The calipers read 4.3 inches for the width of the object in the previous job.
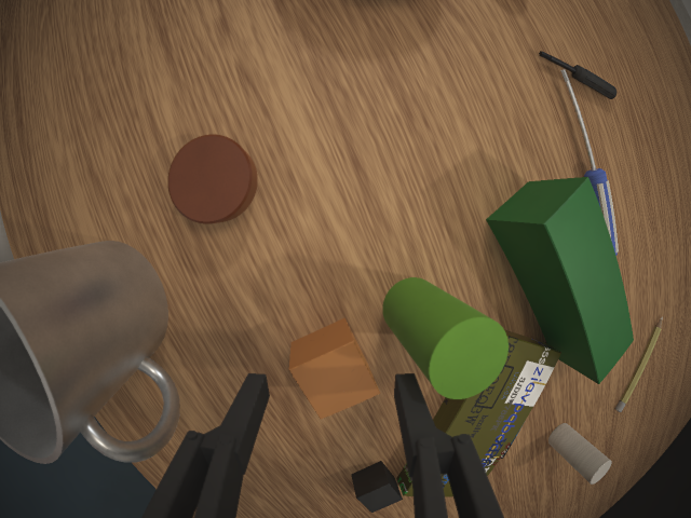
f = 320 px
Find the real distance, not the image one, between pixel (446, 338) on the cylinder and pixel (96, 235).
8.4 inches.
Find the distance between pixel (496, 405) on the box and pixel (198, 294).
8.5 inches.
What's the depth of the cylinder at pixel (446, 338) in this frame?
4.6 inches.
